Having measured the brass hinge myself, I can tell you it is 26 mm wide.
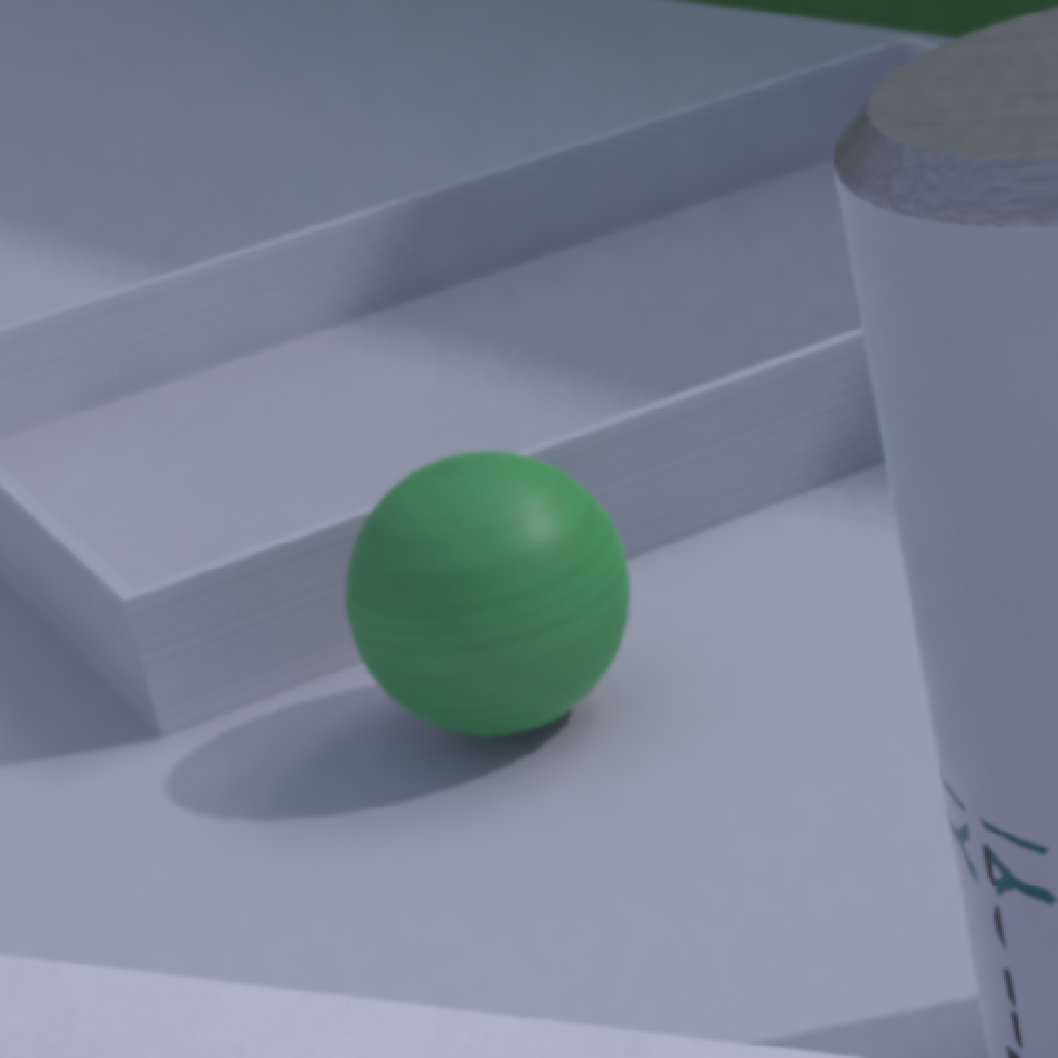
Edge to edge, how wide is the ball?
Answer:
42 mm
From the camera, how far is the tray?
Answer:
631 mm
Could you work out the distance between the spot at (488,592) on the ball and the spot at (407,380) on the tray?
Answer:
179 mm
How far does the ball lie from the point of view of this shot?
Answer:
459 mm
